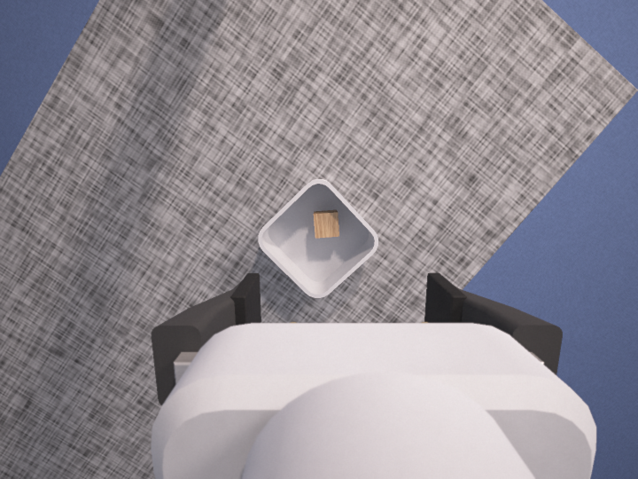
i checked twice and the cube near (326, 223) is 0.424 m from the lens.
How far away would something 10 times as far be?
4.24 m.
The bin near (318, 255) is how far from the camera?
Approx. 0.463 m.
